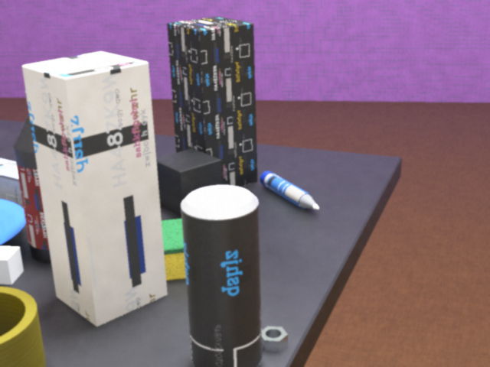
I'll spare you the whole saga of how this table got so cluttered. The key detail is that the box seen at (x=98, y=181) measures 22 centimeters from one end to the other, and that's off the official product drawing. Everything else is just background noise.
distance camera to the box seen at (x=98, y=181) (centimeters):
54
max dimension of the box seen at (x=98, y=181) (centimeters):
22
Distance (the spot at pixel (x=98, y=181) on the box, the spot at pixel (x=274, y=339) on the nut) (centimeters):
18
